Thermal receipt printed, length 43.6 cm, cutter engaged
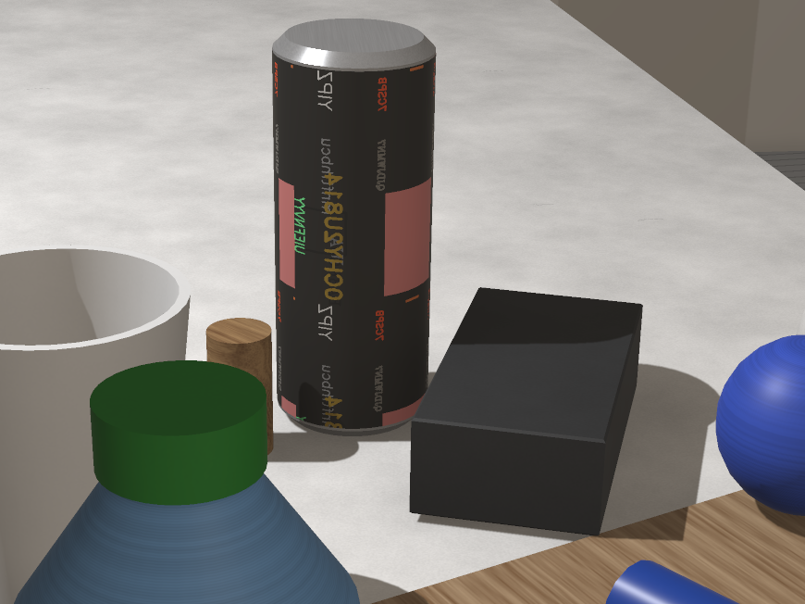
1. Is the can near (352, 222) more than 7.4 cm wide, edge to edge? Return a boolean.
False
